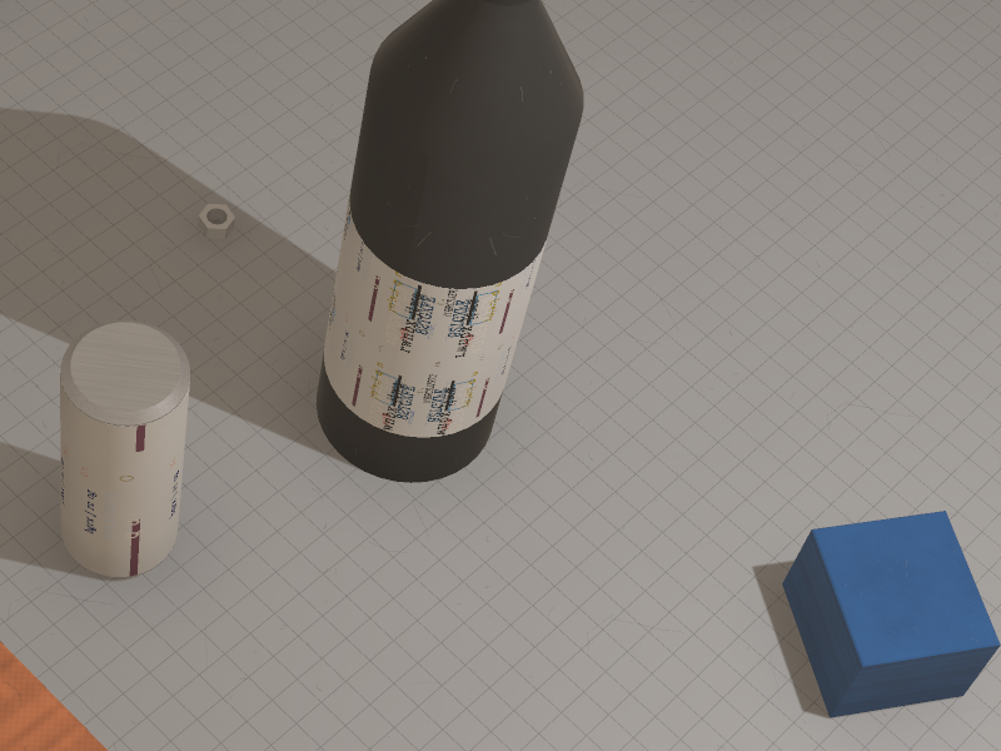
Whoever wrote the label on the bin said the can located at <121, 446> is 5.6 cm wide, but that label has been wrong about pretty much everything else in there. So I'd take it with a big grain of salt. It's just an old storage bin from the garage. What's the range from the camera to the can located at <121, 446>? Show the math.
Real span ≈ 5.2 cm
Edge pixels: (60, 449), (184, 449)
Span in the image = 184 − 60 = 124 px
Focal length ≈ 2190 px
Depth = focal length × real span ÷ span in the image = 2190 × 5.2 ÷ 124 = 91.8 cm
